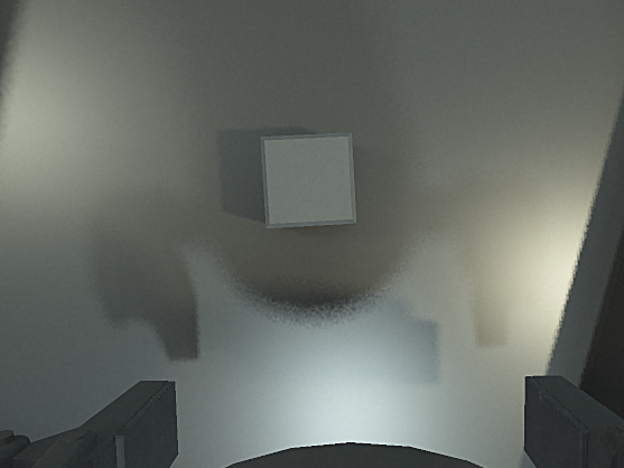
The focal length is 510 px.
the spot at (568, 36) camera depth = 172 millimeters.
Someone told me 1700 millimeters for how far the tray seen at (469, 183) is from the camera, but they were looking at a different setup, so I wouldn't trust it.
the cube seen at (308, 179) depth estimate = 150 millimeters.
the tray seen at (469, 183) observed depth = 176 millimeters.
